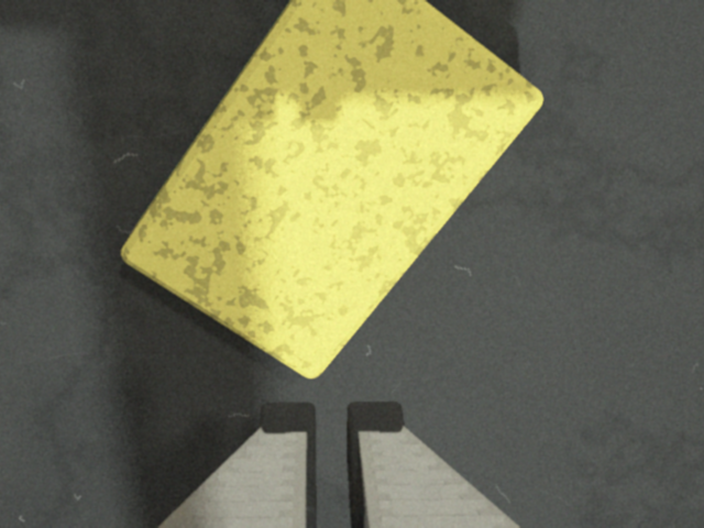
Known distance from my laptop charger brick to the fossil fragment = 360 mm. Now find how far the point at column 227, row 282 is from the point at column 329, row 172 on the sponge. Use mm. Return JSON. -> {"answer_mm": 42}
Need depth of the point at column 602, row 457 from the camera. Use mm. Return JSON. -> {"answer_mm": 298}
